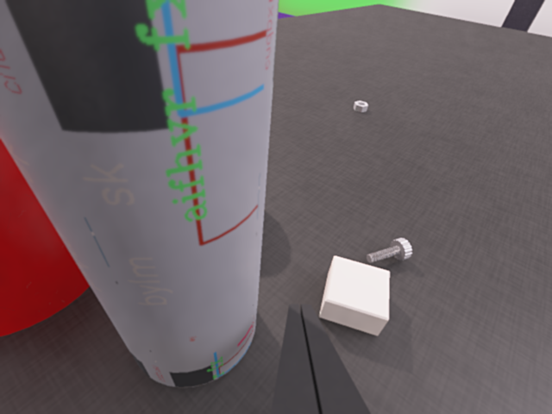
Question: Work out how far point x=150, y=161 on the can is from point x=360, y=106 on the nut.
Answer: 309 mm

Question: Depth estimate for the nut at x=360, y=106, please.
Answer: 317 mm

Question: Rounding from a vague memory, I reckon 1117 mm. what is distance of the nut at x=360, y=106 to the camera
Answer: 317 mm

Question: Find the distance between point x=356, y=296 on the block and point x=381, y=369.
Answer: 31 mm

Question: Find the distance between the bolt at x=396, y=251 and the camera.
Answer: 166 mm

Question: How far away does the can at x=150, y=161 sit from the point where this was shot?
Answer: 45 mm

